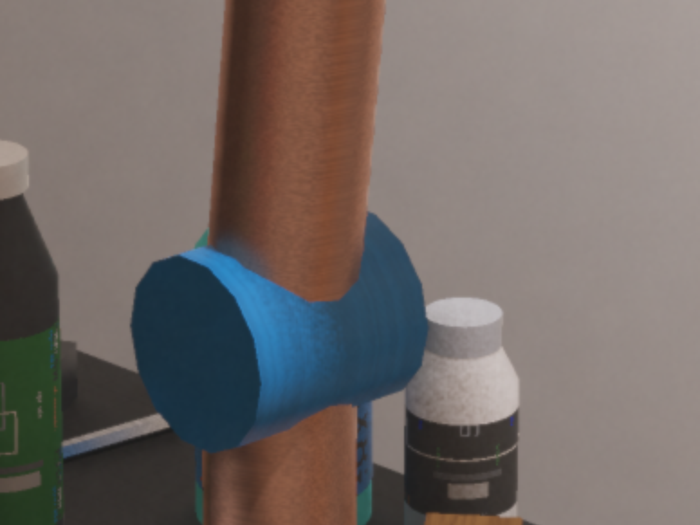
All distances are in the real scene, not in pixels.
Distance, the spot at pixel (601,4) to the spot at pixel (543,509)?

around 0.25 meters

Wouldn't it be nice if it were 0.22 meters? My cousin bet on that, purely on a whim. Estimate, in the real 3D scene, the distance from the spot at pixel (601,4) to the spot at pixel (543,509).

around 0.25 meters

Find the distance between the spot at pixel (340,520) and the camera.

around 1.7 meters

